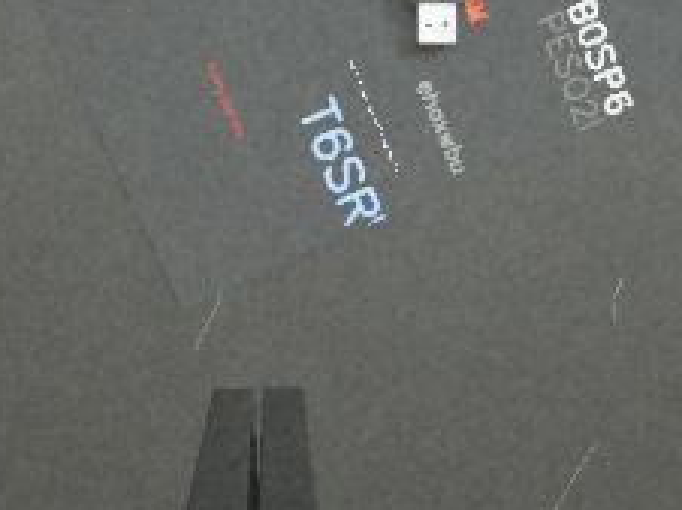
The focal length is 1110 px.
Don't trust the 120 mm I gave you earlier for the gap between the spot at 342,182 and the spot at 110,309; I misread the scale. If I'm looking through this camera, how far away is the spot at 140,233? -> It's 363 mm away.
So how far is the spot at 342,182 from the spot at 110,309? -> It comes to 87 mm.
